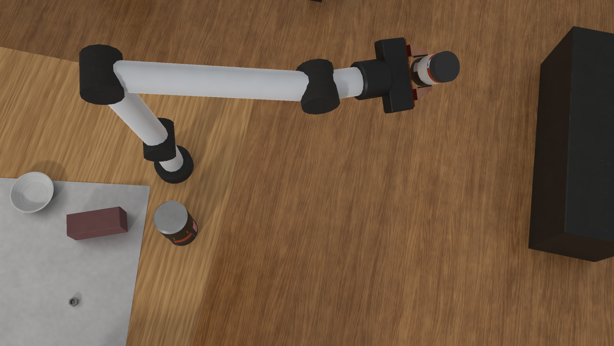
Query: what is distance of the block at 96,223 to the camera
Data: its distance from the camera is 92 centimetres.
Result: 92 centimetres
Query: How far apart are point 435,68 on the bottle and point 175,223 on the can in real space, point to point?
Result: 48 centimetres
